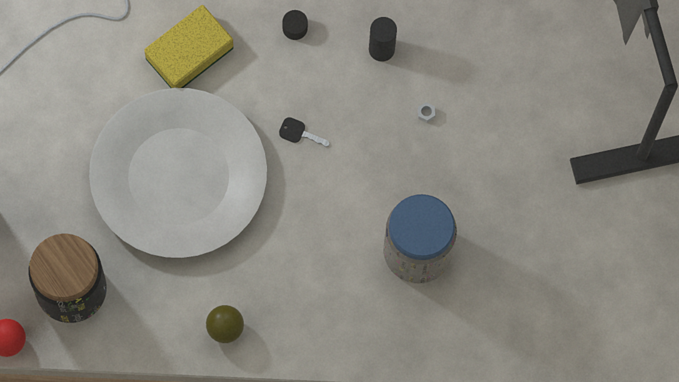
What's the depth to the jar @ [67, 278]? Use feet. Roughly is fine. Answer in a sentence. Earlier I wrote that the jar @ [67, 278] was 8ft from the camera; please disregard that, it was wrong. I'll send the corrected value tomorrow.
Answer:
The camera depth at the jar @ [67, 278] is 9ft.
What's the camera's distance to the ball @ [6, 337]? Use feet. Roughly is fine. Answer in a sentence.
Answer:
The ball @ [6, 337] sits 9ft from the camera.
